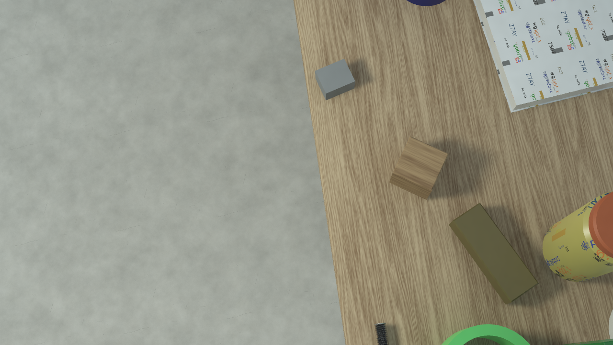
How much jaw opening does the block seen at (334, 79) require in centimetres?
3.7 centimeters
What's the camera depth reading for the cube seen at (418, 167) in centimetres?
76.8 centimeters
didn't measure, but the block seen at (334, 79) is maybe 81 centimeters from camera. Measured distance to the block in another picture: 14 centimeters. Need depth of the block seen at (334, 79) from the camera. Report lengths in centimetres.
81.6 centimeters
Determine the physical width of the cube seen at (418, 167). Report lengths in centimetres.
4.2 centimeters
